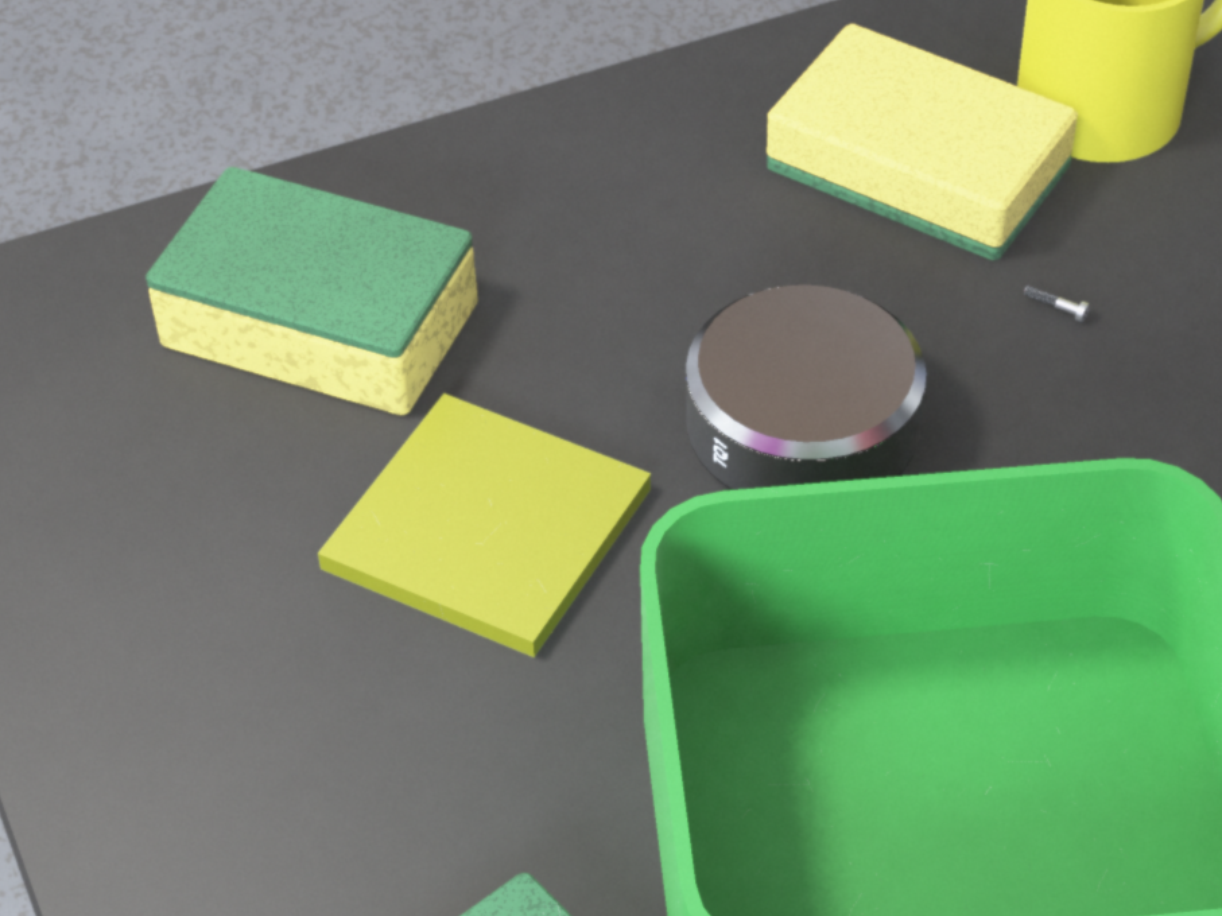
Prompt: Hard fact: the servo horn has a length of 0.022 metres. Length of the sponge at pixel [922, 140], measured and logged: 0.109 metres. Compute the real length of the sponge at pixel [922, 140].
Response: 0.109 metres.

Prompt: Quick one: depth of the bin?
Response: ~0.835 metres.

